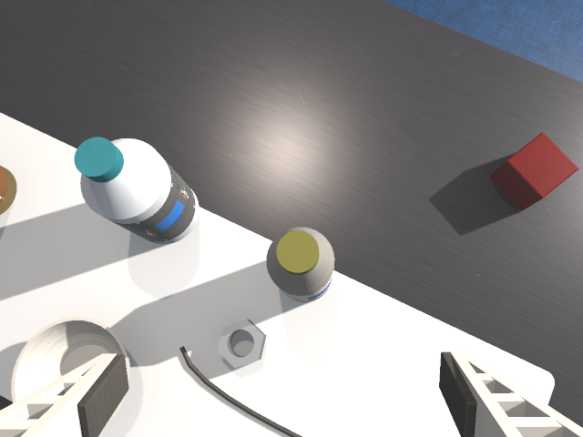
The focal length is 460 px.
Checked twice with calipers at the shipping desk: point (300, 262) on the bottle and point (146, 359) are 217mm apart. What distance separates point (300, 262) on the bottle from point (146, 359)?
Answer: 217mm
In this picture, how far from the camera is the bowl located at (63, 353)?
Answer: 446mm
